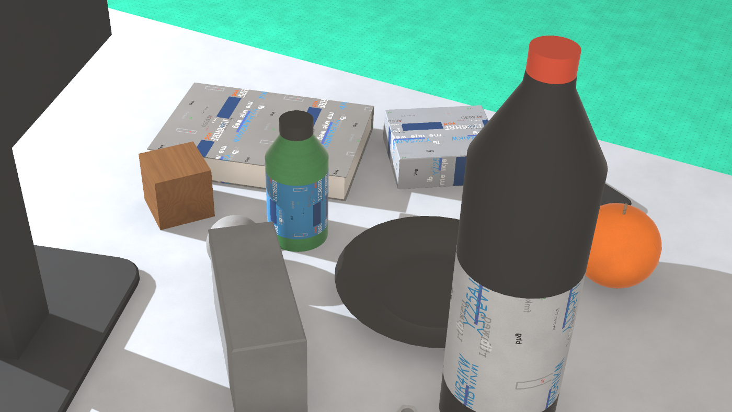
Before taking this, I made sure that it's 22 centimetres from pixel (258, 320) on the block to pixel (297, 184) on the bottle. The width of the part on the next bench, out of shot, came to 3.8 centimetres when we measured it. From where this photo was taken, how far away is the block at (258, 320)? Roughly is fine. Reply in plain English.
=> The depth is 84 centimetres.
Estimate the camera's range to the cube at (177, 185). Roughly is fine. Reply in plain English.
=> It's 108 centimetres away.
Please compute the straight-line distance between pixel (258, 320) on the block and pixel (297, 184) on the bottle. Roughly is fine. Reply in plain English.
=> 22 centimetres
